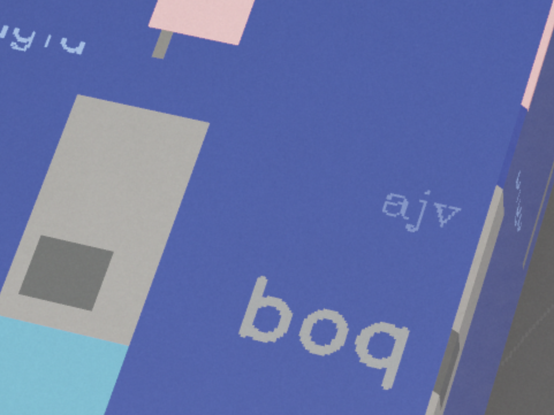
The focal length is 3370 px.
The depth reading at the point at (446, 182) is 16.5 inches.
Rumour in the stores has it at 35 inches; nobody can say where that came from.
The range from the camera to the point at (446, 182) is 16.5 inches.
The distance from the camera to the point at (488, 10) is 17 inches.
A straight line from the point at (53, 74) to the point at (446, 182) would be 2.1 inches long.
